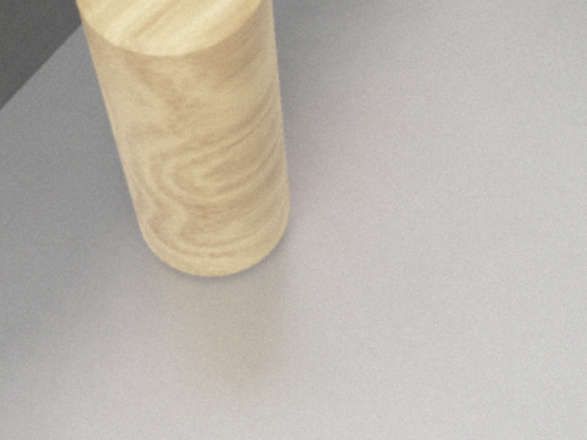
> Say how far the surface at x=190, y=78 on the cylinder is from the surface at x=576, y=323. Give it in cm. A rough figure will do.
Approx. 9 cm
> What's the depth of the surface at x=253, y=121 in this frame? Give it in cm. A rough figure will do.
Approx. 25 cm
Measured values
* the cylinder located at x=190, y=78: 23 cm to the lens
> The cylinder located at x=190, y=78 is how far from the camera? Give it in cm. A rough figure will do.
23 cm
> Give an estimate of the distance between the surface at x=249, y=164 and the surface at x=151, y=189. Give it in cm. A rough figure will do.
Approx. 2 cm
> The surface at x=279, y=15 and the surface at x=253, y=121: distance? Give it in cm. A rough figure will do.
Approx. 7 cm
